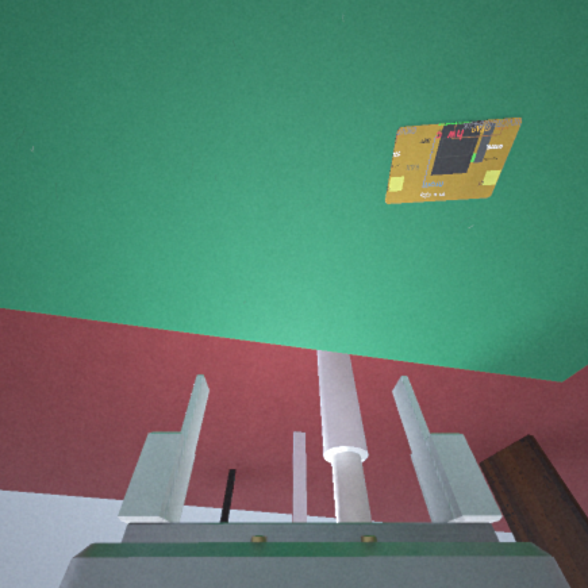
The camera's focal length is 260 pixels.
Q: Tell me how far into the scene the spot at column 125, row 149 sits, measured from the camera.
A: 213 millimetres
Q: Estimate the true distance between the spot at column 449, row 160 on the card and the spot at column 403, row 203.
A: 41 millimetres
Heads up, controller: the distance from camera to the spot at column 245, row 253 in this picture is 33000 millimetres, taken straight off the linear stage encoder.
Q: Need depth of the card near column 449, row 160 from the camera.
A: 217 millimetres
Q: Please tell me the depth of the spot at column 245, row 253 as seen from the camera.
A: I think there's been a mix-up: it looks like 265 millimetres, not 33000 millimetres.
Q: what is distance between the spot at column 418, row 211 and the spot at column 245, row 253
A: 163 millimetres
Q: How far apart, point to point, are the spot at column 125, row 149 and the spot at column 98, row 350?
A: 1597 millimetres
